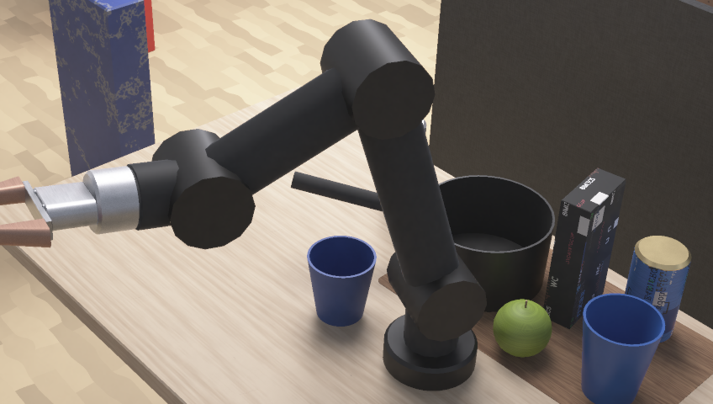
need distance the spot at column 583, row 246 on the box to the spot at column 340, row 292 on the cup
About 29 cm.
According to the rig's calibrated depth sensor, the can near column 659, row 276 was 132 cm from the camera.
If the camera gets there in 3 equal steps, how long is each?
44 cm.
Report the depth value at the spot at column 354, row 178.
About 166.4 cm.
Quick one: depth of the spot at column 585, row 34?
About 183.7 cm.
